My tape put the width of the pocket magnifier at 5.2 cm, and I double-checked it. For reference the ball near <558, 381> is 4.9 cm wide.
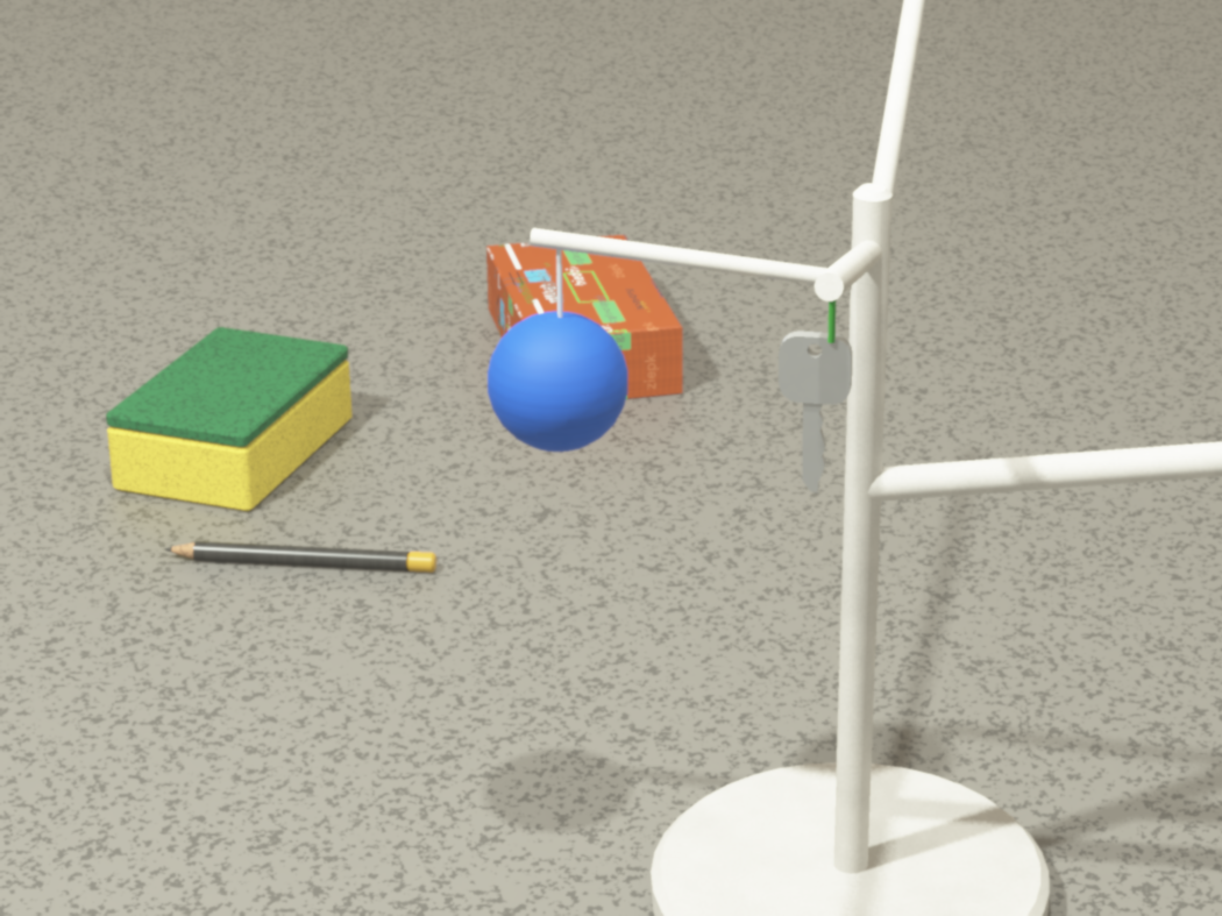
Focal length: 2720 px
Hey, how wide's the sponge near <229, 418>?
Measured across, the sponge near <229, 418> comes to 11 cm.

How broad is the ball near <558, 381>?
The ball near <558, 381> has a width of 4.9 cm.

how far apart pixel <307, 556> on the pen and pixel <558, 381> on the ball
Going straight from pixel <307, 556> on the pen to pixel <558, 381> on the ball covers 37.1 cm.

